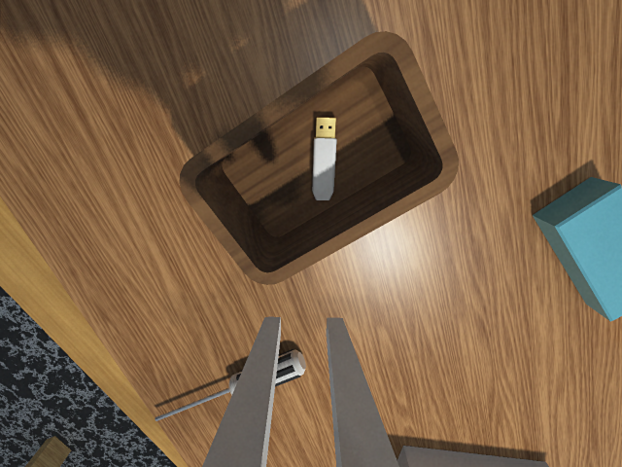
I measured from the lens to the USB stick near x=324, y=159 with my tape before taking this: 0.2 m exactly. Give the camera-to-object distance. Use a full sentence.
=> In camera coordinates, the USB stick near x=324, y=159 has a depth of 0.2 m.
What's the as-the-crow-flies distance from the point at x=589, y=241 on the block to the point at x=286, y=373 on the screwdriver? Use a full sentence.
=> The distance from the point at x=589, y=241 on the block to the point at x=286, y=373 on the screwdriver is 0.232 m.
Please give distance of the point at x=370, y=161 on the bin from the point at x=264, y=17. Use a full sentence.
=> The straight-line distance between the point at x=370, y=161 on the bin and the point at x=264, y=17 is 0.104 m.
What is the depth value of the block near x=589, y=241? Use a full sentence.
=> The camera sees the block near x=589, y=241 at a depth of 0.207 m.
